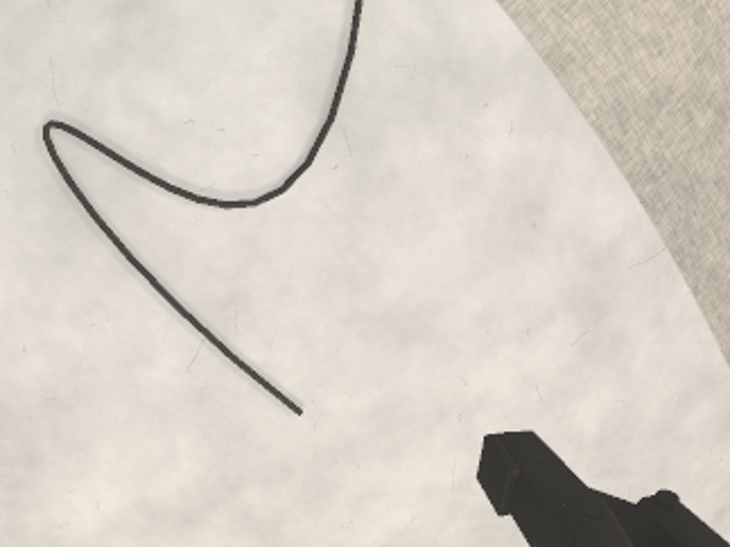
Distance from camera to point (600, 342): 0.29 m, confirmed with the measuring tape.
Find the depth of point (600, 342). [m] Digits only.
0.29

